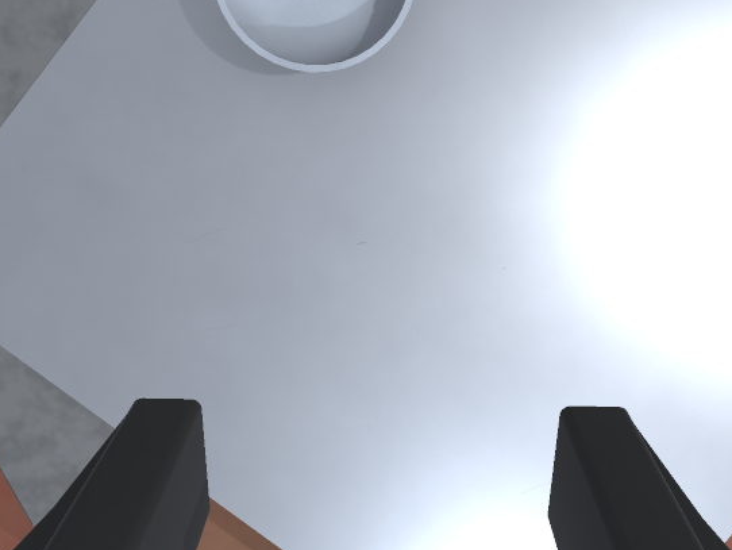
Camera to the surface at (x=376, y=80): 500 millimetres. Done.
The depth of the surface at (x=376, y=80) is 500 millimetres.
